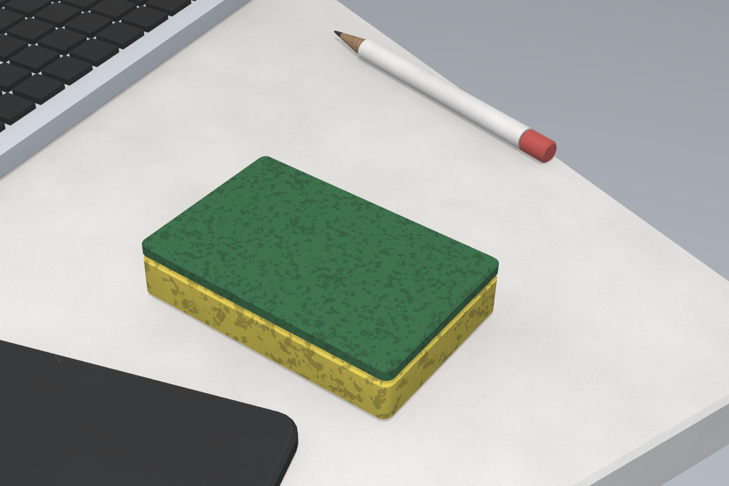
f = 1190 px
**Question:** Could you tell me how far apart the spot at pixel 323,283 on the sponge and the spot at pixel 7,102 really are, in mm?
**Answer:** 187 millimeters

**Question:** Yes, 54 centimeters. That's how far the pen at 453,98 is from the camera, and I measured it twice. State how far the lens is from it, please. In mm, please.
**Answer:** 540 millimeters

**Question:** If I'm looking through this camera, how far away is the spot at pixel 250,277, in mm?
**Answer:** 414 millimeters

